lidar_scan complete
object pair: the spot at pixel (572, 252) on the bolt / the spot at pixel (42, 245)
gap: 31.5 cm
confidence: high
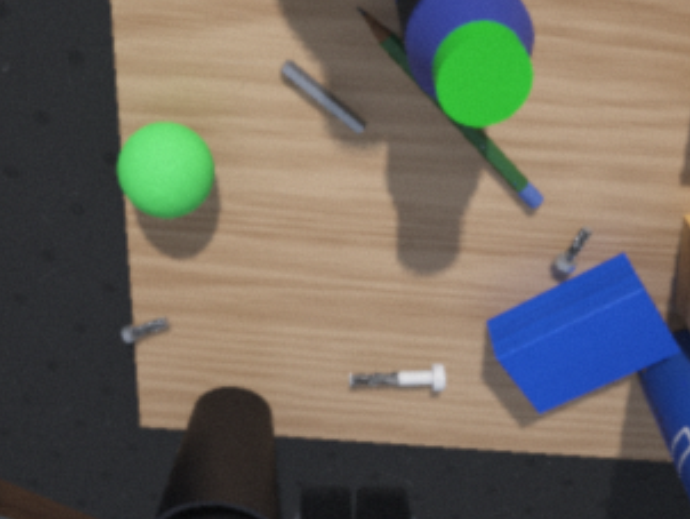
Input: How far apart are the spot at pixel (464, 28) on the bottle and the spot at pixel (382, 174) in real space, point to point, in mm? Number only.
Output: 159
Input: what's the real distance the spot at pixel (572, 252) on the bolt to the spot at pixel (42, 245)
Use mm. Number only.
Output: 315
